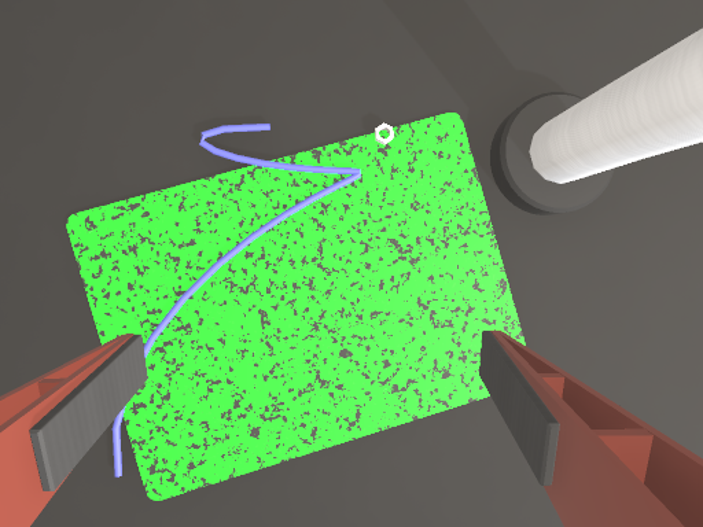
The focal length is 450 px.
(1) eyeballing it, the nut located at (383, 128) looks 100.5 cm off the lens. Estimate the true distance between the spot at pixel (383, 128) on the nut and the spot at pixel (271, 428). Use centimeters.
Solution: 24.1 cm
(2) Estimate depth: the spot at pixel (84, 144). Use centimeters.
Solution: 32.8 cm
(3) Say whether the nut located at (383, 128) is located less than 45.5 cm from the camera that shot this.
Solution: yes
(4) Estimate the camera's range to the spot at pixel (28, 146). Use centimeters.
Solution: 32.5 cm
